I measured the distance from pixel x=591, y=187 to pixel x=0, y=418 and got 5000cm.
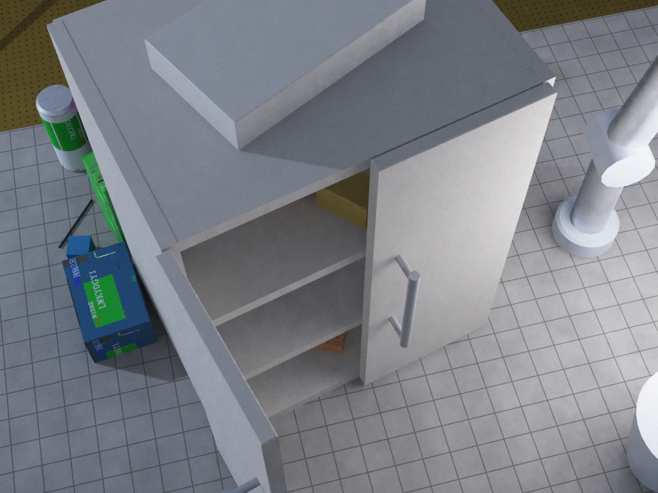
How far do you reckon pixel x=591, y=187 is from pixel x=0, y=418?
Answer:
It looks closer to 78.2cm, so I'd double-check that 5000cm.
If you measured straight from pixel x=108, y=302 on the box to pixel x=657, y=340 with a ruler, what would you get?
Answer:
69.6cm
